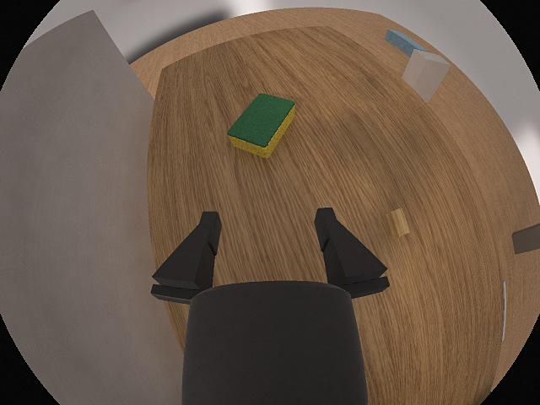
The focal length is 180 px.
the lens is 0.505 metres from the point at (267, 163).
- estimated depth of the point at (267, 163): 0.505 metres.
